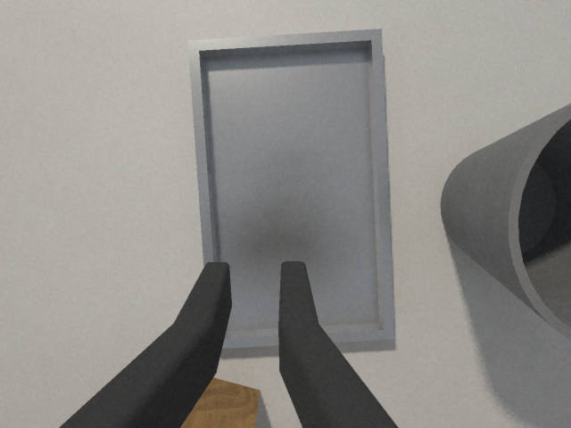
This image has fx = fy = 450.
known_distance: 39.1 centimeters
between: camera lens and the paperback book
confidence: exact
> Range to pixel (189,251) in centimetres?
The camera is 23.1 centimeters from pixel (189,251).
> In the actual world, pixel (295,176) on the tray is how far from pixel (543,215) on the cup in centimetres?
It comes to 12.6 centimeters.
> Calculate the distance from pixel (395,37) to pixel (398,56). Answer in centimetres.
It comes to 1 centimeter.
